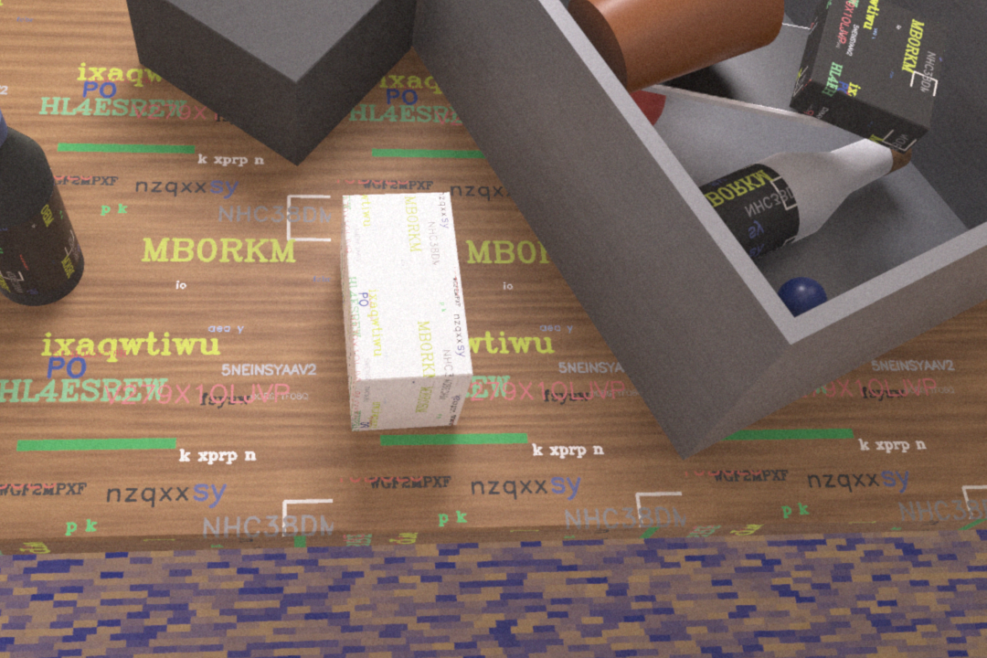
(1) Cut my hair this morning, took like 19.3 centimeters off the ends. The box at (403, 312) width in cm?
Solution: Approximately 6.9 centimeters
